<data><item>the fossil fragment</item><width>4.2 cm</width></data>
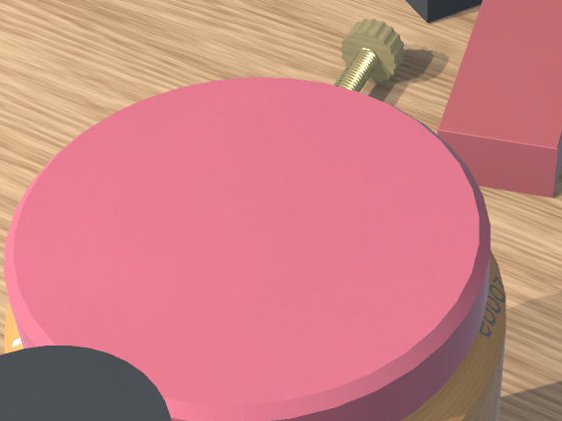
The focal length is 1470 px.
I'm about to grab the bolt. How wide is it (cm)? approx. 2 cm
